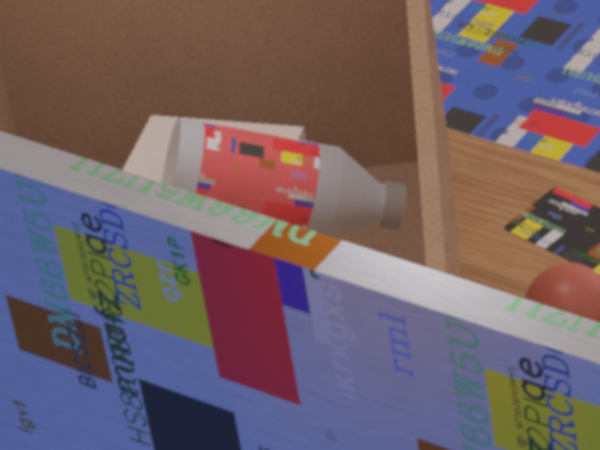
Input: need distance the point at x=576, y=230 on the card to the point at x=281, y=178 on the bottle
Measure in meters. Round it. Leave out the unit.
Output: 0.2
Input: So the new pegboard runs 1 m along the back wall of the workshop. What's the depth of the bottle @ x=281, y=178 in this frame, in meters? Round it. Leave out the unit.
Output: 2.1
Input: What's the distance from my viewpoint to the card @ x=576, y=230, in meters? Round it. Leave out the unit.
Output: 2.2
